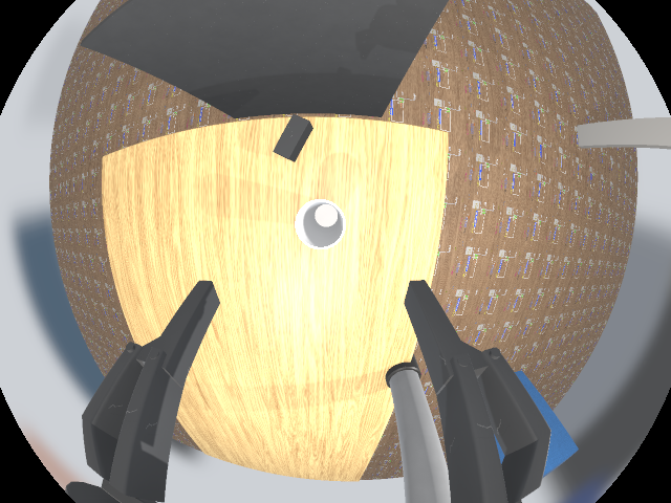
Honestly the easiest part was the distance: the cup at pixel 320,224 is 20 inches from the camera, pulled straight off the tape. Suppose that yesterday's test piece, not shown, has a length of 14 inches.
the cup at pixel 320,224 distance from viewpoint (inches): 20
